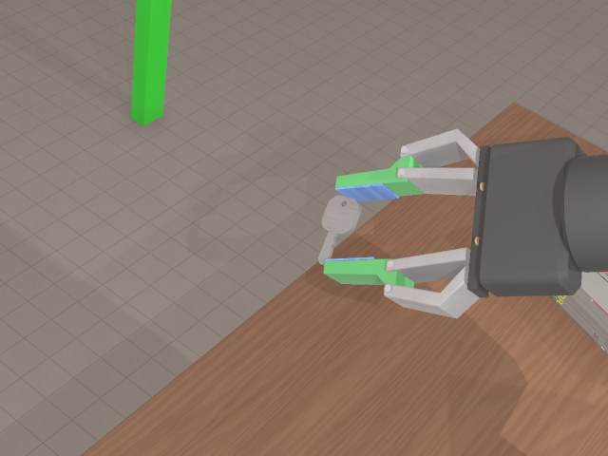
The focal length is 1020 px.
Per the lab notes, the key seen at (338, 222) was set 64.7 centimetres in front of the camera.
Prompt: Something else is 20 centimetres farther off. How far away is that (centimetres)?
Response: 84.7 centimetres.

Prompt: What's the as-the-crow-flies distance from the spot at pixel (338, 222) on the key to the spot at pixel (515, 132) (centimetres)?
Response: 53.2 centimetres.

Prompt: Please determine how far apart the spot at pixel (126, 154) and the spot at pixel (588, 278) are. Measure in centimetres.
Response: 118 centimetres.

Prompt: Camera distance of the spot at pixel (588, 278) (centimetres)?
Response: 91 centimetres.

